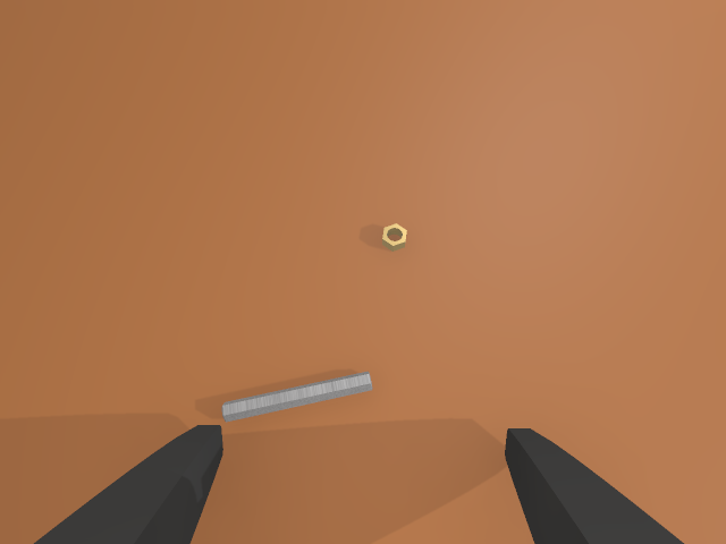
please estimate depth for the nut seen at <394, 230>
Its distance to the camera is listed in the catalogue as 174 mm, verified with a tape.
174 mm.
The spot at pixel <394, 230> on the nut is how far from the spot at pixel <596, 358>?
82 mm.
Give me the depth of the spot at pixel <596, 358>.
153 mm.
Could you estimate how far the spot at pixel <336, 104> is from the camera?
208 mm.
